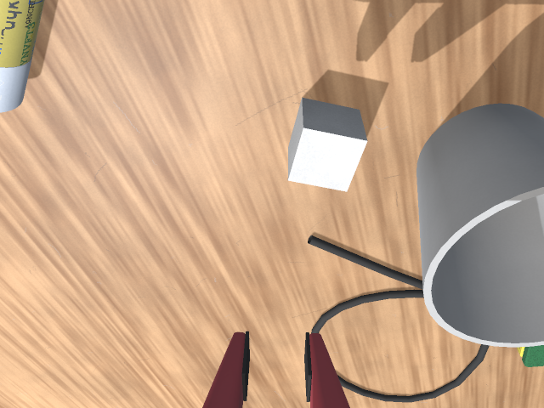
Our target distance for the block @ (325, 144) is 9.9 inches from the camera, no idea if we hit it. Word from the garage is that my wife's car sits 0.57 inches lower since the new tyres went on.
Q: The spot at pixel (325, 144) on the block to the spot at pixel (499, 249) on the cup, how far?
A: Roughly 4.3 inches.
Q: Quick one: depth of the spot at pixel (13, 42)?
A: 6.6 inches, roughly.
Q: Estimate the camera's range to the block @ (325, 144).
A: Its depth is about 7.5 inches.
